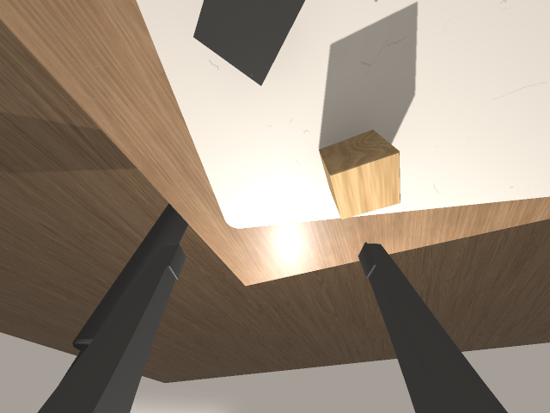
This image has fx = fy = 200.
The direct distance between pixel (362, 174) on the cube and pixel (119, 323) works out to 13.9 centimeters.
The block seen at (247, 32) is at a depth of 7.9 centimeters.
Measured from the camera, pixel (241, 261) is 24.4 centimeters away.
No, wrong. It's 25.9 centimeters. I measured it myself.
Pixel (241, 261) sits 25.9 centimeters from the camera.
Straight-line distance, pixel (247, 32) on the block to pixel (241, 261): 23.1 centimeters.
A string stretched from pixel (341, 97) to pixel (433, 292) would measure 265.7 centimeters.
